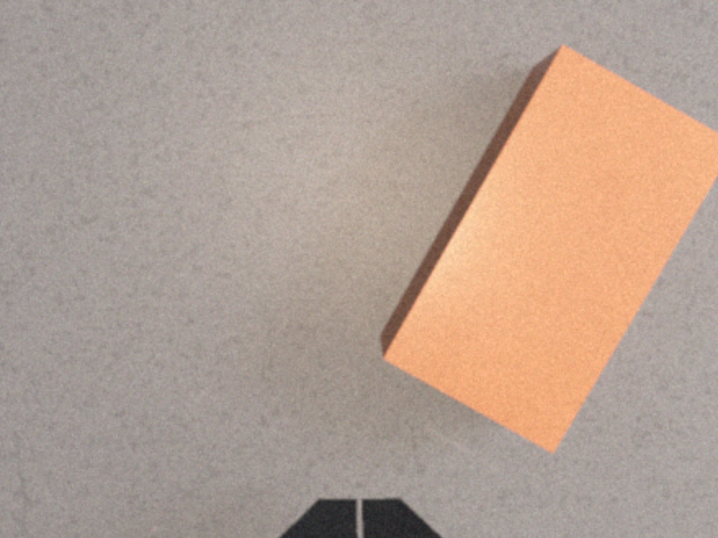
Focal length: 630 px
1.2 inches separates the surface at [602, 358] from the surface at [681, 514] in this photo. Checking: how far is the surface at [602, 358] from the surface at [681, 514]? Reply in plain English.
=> It comes to 1.2 inches.
